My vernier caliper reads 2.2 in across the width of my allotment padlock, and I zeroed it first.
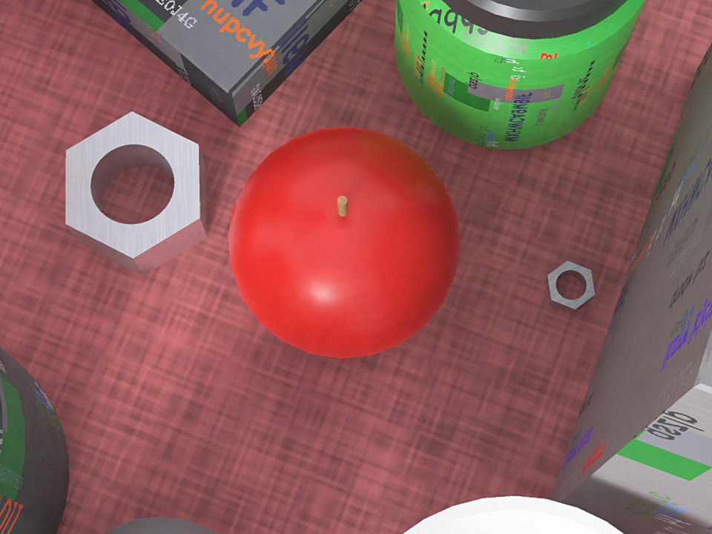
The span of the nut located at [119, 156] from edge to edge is 1.7 in.
